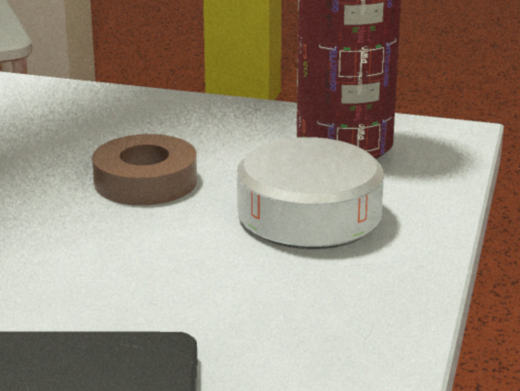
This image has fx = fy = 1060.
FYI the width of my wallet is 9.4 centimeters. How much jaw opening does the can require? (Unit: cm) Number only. 8.2
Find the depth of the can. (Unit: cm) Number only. 58.3
